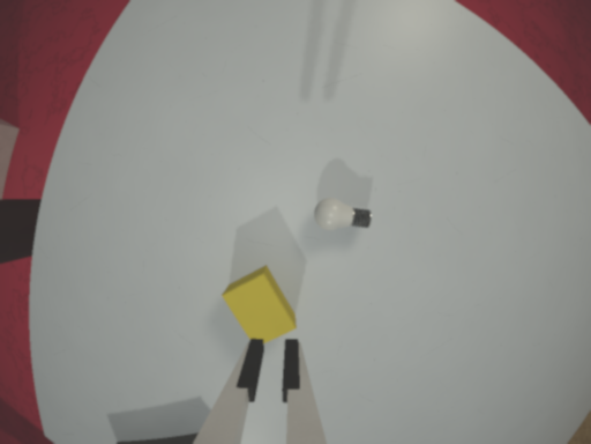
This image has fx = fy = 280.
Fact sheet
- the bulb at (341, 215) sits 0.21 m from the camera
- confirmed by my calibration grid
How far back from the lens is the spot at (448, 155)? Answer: The camera is 0.234 m from the spot at (448, 155).
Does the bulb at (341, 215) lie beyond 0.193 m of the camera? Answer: yes
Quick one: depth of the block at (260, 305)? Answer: That's 0.206 m.
